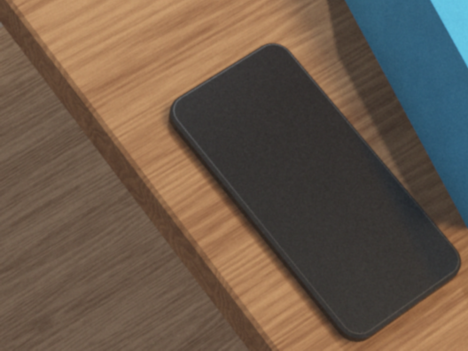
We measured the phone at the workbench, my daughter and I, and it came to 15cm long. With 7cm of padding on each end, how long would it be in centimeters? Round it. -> 29
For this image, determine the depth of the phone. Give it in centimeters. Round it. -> 97
